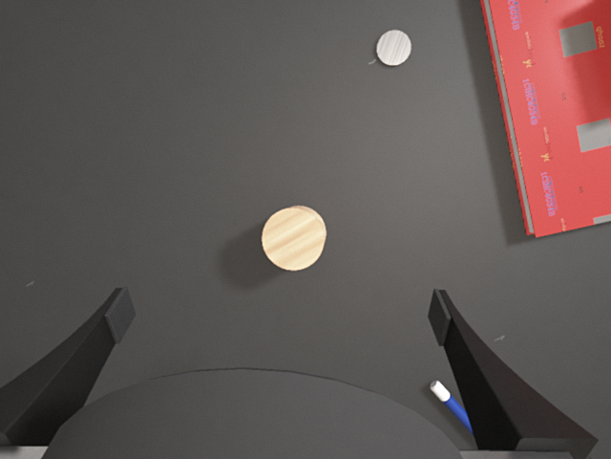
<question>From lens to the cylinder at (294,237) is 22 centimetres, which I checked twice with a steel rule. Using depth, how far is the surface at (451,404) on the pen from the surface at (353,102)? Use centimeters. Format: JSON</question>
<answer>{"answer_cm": 20.9}</answer>
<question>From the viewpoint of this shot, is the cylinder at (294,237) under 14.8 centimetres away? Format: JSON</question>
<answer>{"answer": false}</answer>
